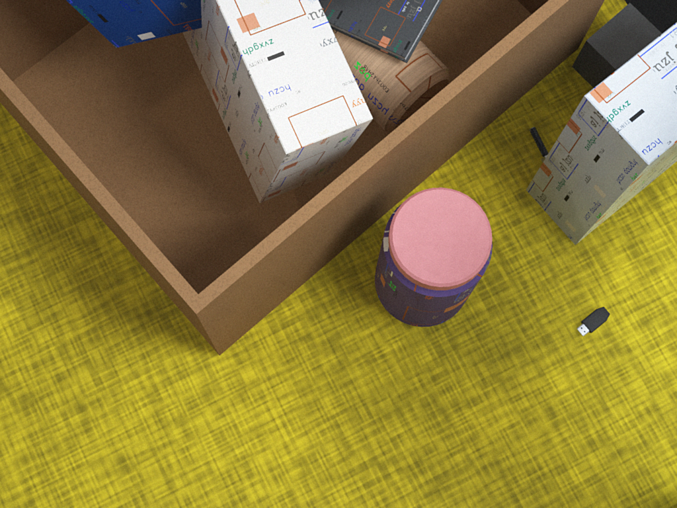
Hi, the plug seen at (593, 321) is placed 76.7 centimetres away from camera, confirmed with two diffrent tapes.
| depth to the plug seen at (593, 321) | 76.7 centimetres |
